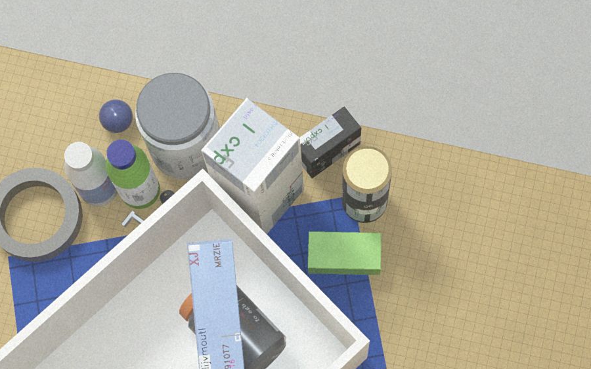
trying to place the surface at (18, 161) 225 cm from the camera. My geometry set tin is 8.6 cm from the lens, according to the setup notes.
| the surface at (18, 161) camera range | 154 cm |
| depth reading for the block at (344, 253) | 146 cm |
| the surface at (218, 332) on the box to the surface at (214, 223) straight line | 19 cm |
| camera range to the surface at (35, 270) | 150 cm |
